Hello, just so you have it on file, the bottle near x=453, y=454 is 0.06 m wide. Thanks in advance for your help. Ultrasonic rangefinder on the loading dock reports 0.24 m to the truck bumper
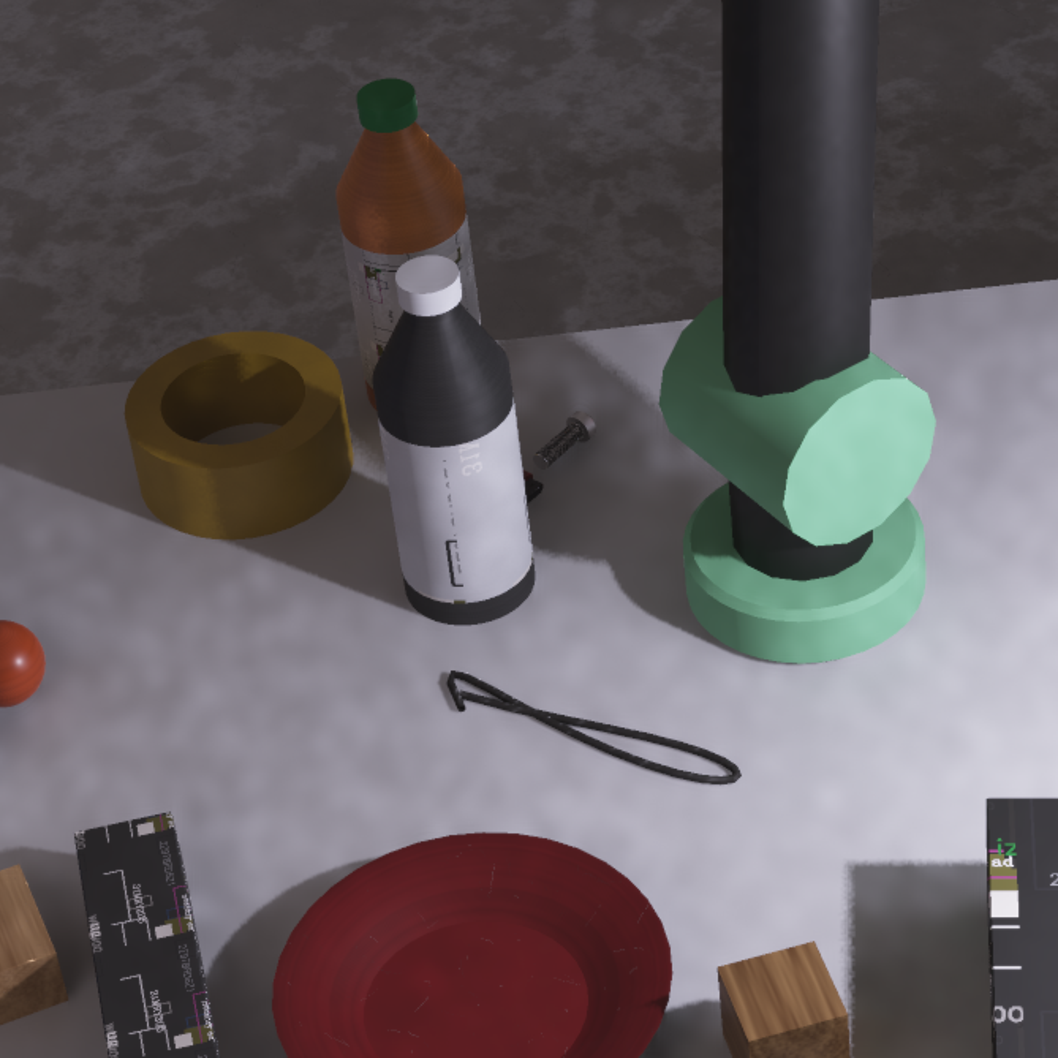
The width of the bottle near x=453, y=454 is 0.06 m.
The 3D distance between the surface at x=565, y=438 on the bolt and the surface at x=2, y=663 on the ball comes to 0.3 m.
